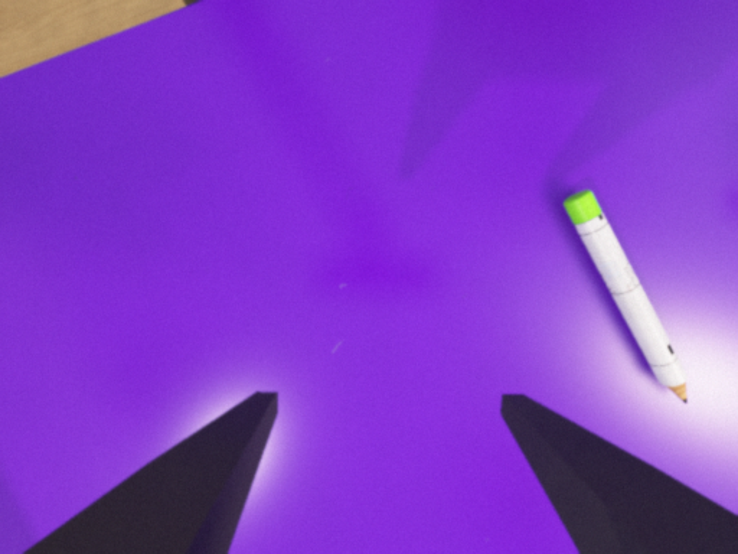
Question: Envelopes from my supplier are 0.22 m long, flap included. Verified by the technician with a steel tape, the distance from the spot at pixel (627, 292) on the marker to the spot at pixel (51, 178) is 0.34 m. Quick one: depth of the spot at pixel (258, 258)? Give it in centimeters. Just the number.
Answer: 23

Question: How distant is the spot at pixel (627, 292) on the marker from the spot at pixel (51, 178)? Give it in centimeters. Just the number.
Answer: 34

